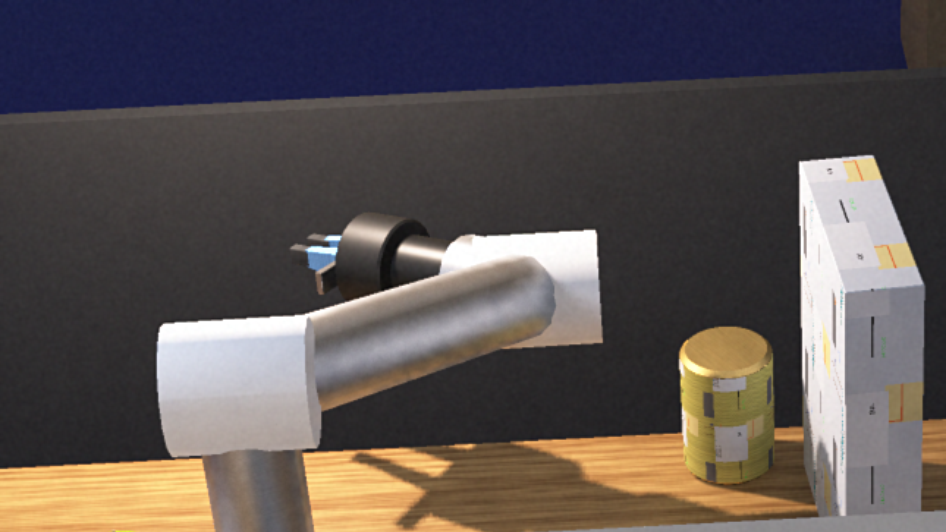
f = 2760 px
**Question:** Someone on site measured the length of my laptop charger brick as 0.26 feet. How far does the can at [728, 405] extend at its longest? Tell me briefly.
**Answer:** Somewhere around 0.4 feet.

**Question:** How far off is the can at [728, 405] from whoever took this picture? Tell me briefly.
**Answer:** It's roughly 7.2 feet from the lens.

